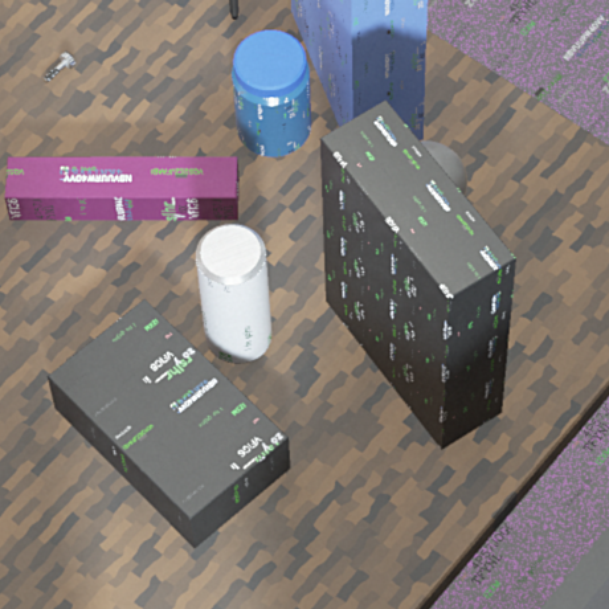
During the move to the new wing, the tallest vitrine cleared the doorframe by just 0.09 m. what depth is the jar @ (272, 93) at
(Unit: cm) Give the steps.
True size: about 6.1 cm
Opposite edges: (233, 95), (309, 91)
Size in the image = sqrt((309 - 233)^2 + (95 - 91)^2) = 76 px
Focal length: about 2680 px
Distance from the camera = focal length * true size / size in the image = 2680 * 6.1 / 76 = 215.1 cm
